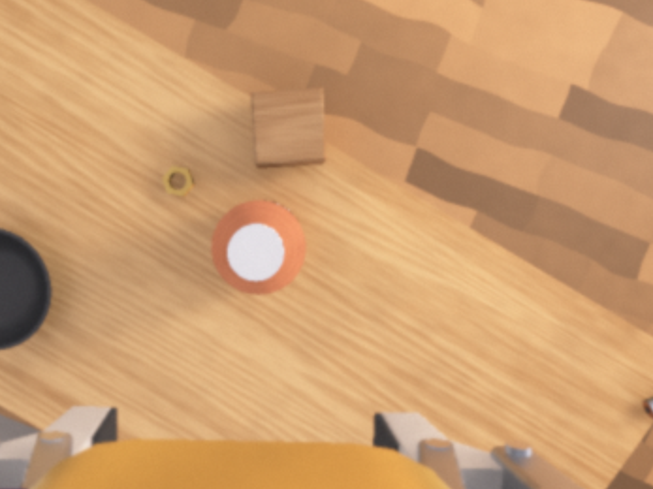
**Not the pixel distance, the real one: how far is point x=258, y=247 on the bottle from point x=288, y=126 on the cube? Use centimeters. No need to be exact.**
10 centimetres

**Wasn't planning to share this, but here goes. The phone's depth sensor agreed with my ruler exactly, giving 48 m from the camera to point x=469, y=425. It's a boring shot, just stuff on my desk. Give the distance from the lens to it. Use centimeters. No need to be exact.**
Roughly 48 centimetres. The 48 m figure must have the wrong number or unit.

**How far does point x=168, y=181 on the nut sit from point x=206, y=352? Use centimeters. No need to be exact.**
13 centimetres

